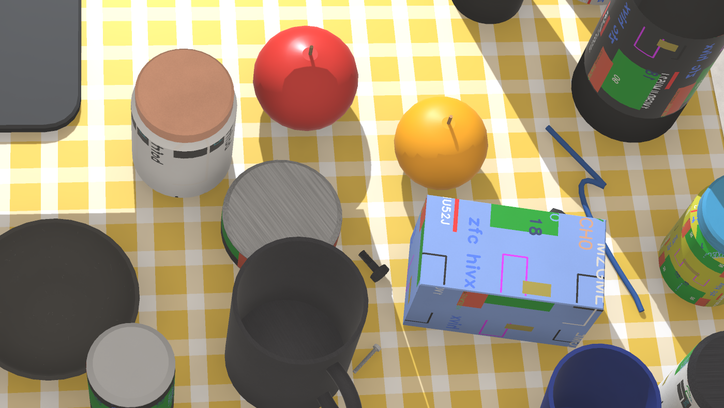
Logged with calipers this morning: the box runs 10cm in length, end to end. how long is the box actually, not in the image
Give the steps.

Real size = 10.0 cm (from the question)
So the length is 10.0 cm.
